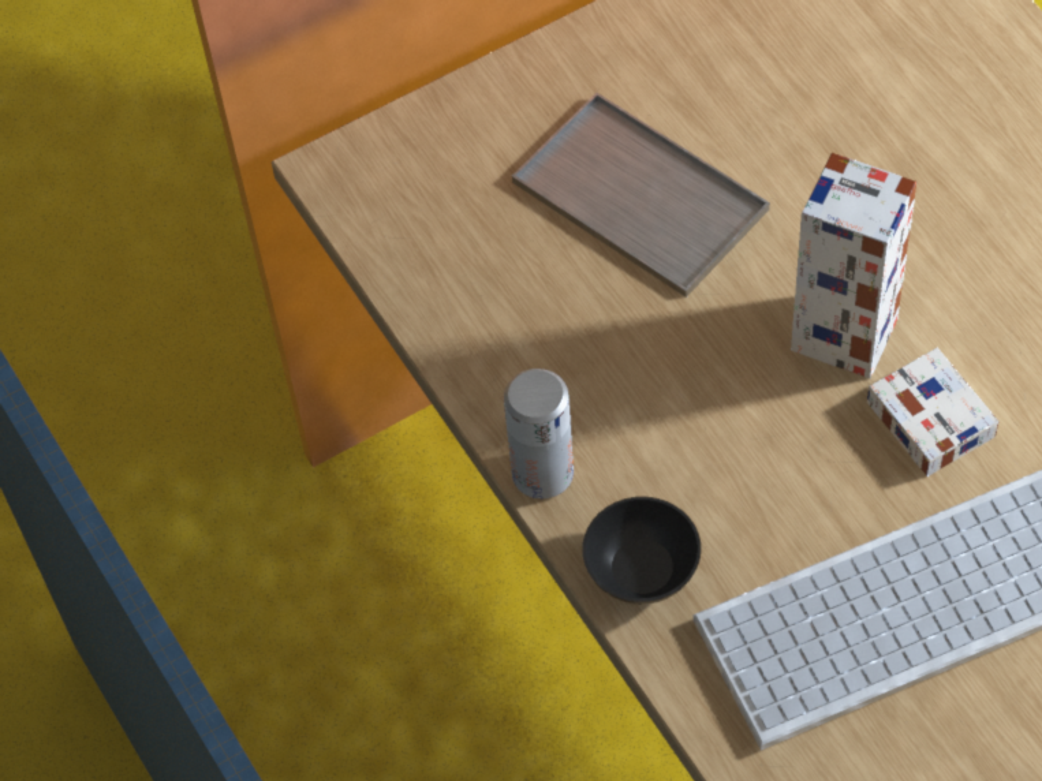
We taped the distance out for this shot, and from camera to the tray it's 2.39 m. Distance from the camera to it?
It's 2.39 m.
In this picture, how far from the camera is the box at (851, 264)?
Depth: 2.15 m.
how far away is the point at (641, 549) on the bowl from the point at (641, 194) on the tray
It comes to 0.38 m.
